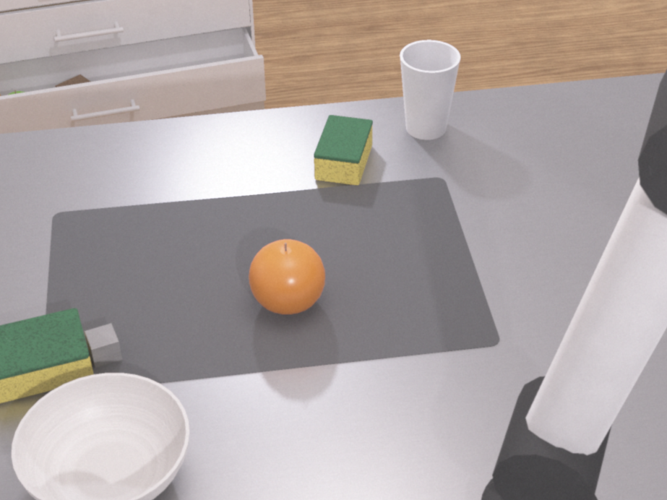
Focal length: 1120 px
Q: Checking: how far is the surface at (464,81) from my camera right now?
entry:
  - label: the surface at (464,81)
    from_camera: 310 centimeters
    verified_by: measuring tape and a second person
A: 310 centimeters.
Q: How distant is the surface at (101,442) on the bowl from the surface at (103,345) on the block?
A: 12.1 centimeters.
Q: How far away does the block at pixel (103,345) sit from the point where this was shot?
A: 127.5 centimeters.
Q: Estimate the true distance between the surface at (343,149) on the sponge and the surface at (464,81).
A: 164.3 centimeters.
